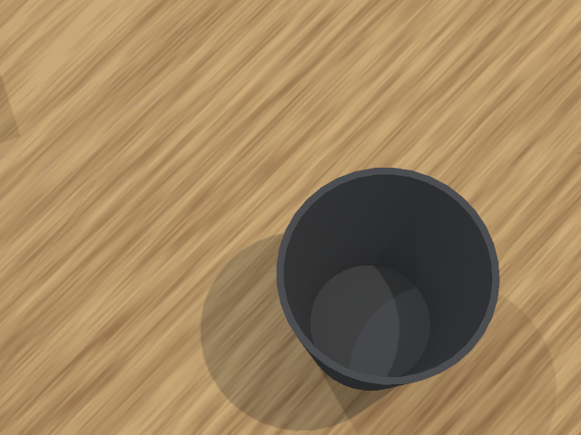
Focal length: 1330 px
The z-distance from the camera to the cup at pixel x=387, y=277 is 64 cm.
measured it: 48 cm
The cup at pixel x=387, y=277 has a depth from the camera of 48 cm.
